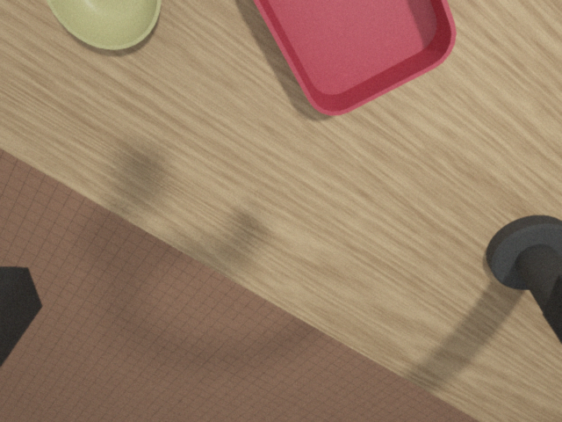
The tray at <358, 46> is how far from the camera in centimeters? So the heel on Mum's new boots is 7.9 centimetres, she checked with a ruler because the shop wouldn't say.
Approx. 38.4 centimetres

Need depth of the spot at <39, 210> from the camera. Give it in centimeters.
Approx. 131.6 centimetres

